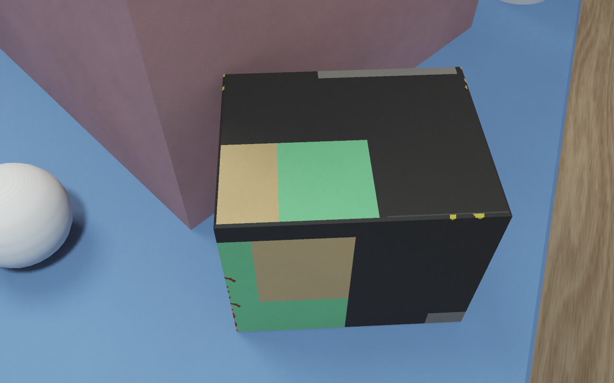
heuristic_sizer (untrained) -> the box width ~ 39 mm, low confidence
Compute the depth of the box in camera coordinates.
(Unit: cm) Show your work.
Real size ≈ 8.1 cm
Opposite edges: (215, 204), (503, 190)
Apparent size = √((503 − 215)² + (204 − 190)²) = 288 px
Focal length ≈ 560 px
Depth = focal length × real size / apparent size = 560 × 8.1 / 288 = 15.8 cm
